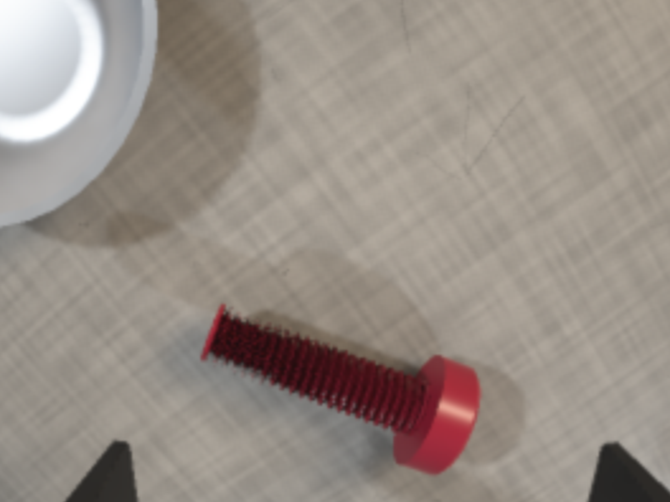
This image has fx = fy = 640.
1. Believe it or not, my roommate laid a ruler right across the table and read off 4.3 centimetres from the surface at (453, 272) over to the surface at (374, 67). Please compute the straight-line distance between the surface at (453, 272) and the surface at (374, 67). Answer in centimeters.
4.3 centimetres
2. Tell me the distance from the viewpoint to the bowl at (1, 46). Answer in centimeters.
That's 11.2 centimetres.
